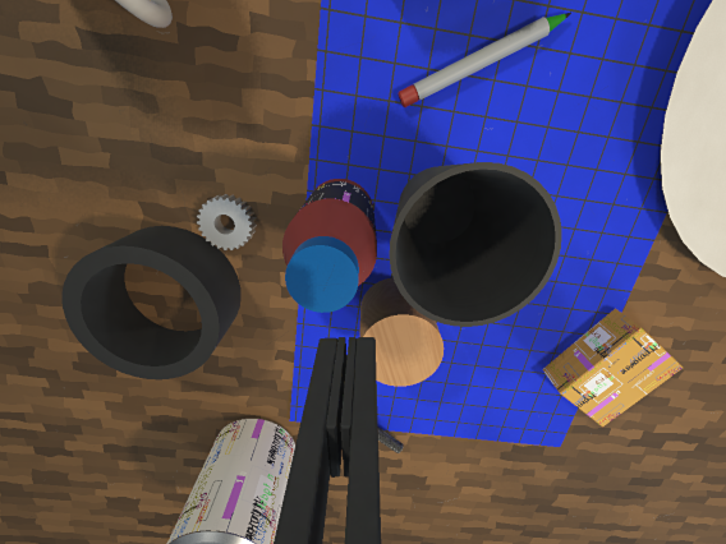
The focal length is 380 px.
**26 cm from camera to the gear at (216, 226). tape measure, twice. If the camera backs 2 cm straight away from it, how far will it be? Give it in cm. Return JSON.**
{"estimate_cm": 28}

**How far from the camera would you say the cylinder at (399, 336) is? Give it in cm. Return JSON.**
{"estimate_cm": 23.3}

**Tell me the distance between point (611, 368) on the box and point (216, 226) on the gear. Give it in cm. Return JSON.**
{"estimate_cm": 30.2}

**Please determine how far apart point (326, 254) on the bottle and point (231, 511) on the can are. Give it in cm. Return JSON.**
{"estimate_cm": 20.8}

